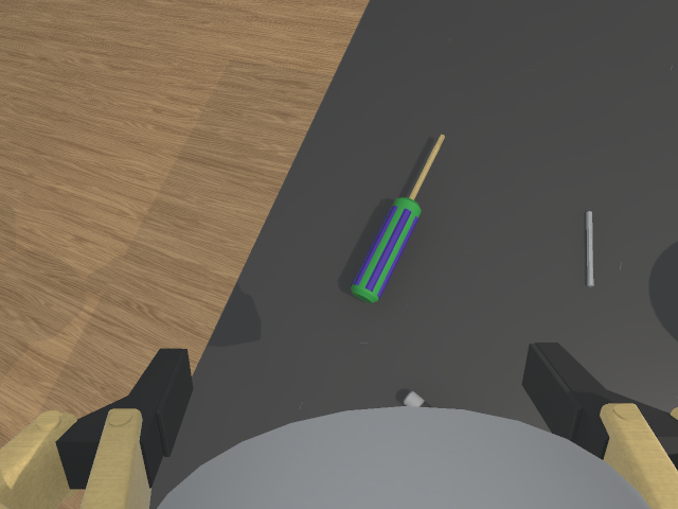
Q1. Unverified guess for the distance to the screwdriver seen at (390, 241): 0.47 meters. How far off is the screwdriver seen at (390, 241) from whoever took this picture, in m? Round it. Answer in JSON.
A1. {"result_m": 0.34}

